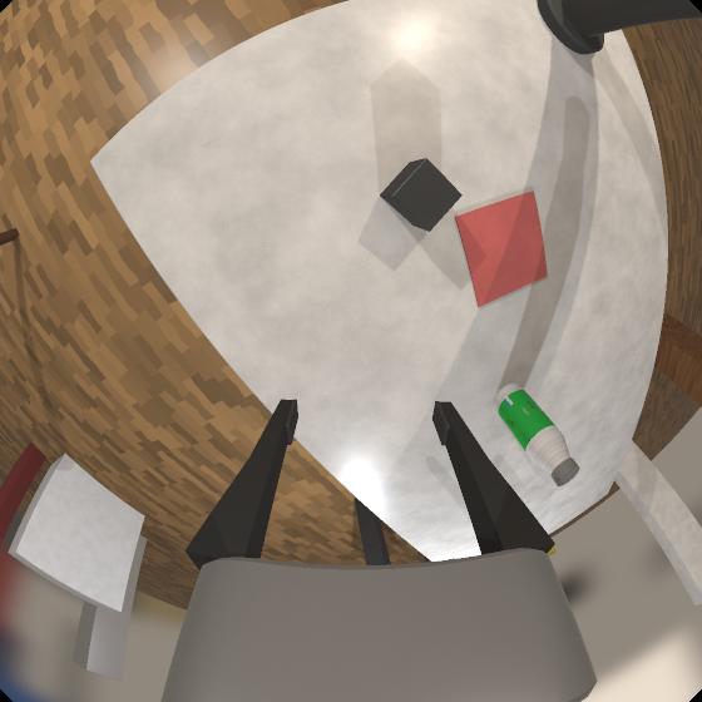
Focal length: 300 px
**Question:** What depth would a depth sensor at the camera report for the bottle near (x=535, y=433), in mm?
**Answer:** about 273 mm

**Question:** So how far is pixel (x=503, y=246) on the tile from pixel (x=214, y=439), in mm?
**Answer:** about 1278 mm

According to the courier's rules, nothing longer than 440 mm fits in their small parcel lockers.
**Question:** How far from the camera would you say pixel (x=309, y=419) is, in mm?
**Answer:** about 321 mm

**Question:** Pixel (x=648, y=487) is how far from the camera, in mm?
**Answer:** about 1079 mm

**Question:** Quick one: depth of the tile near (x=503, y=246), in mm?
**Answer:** about 249 mm

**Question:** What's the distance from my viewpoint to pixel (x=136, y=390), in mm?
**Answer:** about 1009 mm

